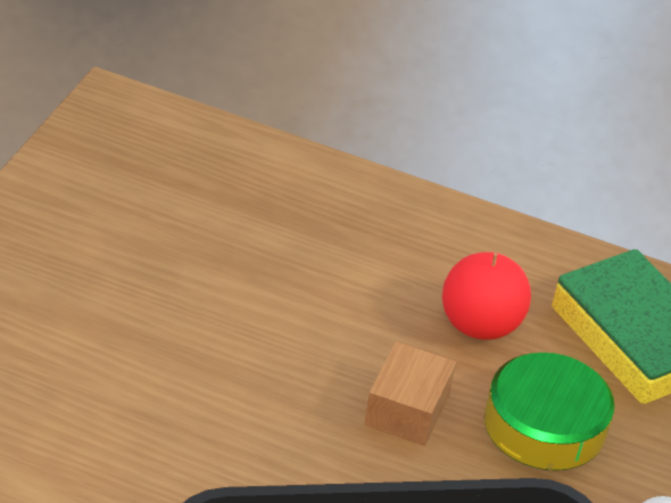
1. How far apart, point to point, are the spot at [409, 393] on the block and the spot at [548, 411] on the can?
about 93 mm
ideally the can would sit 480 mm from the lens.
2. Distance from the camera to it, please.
about 1153 mm
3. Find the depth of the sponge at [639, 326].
about 1223 mm
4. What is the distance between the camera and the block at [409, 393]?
about 1155 mm
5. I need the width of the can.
about 83 mm
